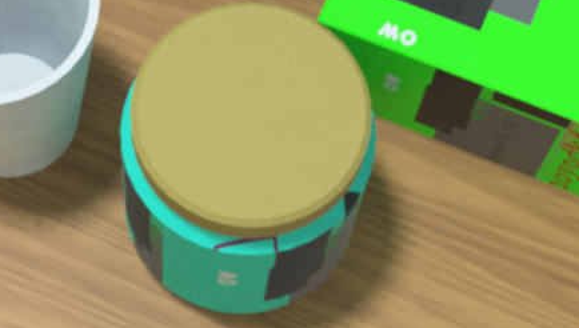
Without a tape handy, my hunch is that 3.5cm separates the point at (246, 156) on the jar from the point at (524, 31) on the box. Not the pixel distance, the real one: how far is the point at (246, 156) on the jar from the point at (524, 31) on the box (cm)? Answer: about 11.9cm
